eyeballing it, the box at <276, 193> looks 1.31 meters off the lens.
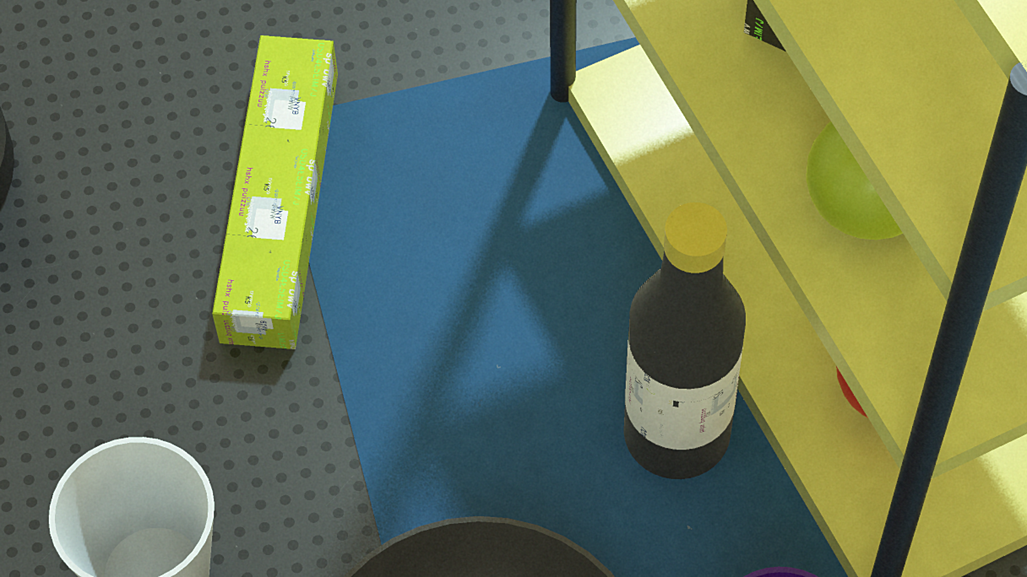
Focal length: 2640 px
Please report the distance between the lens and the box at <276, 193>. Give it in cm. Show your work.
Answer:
Actual size ≈ 4.8 cm
Endpoints: (234, 185), (318, 198)
Size in pixels = √((318 - 234)² + (198 - 185)²) = 85 px
Distance from the camera = focal length · actual size / size in pixels = 2640 · 4.8 / 85 = 149.1 cm
